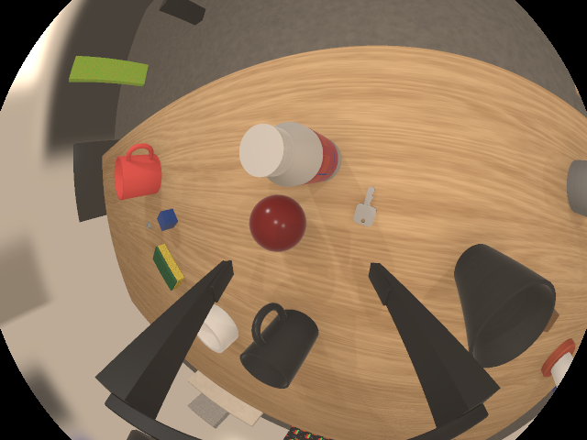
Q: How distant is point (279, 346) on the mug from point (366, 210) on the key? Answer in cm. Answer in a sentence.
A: From point (366, 210) on the key to point (279, 346) on the mug it is 17.1 cm.
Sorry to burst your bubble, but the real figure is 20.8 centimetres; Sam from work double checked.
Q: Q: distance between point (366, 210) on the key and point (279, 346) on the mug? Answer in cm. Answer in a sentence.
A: Measured in 3D, the distance from point (366, 210) on the key to point (279, 346) on the mug is 20.8 cm.
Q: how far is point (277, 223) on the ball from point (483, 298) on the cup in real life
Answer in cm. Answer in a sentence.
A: The segment joining point (483, 298) on the cup and point (277, 223) on the ball has a length of 20.5 cm.
